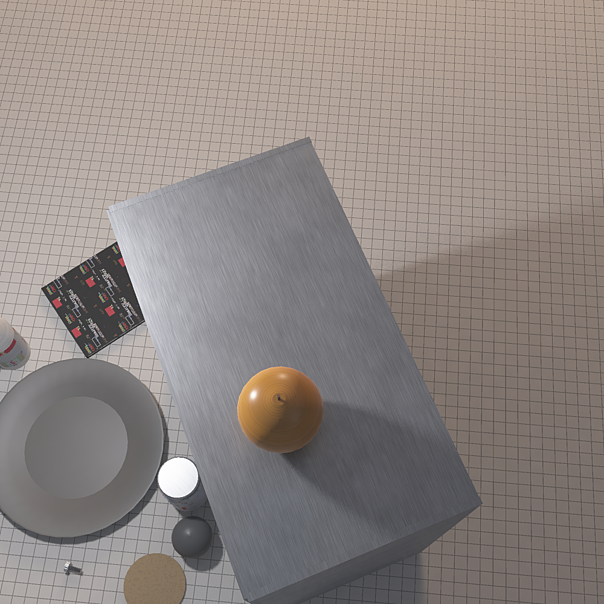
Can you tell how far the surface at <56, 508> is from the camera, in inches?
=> 46.8 inches
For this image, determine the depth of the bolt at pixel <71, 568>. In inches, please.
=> 45.6 inches
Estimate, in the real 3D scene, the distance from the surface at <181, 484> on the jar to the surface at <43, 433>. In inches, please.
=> 10.3 inches
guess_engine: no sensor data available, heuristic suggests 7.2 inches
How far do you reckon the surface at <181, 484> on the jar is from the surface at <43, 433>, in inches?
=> 10.3 inches
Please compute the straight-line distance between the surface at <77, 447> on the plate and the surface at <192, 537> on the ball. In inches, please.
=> 9.1 inches
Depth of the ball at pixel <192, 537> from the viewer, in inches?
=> 44.4 inches
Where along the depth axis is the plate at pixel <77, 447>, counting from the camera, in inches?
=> 48.3 inches
